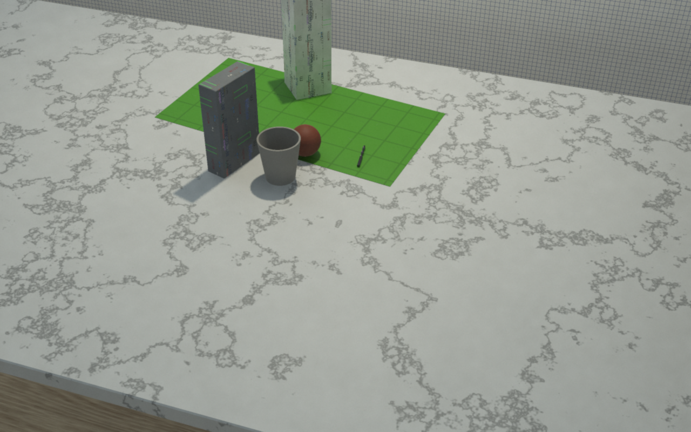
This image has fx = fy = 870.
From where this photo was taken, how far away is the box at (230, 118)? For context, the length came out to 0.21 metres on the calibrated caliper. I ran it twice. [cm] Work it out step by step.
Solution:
True size = 21.0 cm (as stated)
Endpoints: (225, 68), (236, 169)
Size in the image = sqrt((236 - 225)**2 + (169 - 68)**2) = 102 px
Depth = focal length * true size / size in the image = 870 * 21.0 / 102 = 179.1 cm
